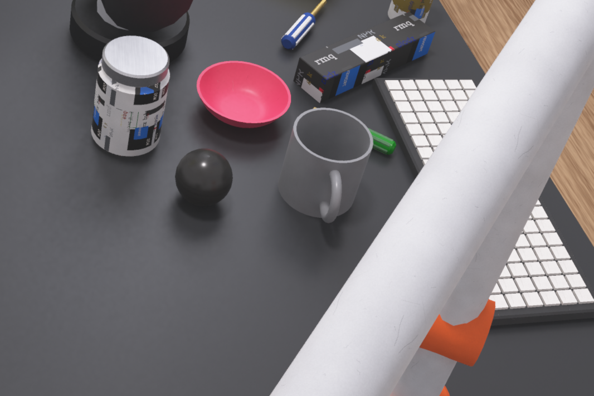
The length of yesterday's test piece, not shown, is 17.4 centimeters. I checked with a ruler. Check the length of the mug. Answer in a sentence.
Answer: Along its longest axis, the mug measures 11.1 centimeters.
